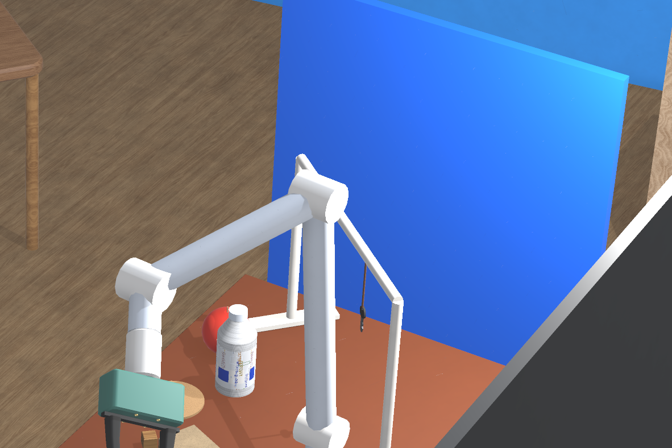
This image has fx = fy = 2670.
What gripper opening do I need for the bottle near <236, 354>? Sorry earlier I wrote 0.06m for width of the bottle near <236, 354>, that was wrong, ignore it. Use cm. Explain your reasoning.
Distance ≈ 418.7 cm
Edges: (217, 349), (256, 351)
Apparent size = √((256 - 217)² + (351 - 349)²) = 39 px
Physical size = distance × apparent size / focal length = 418.7 × 39 / 2670 = 6.1 cm
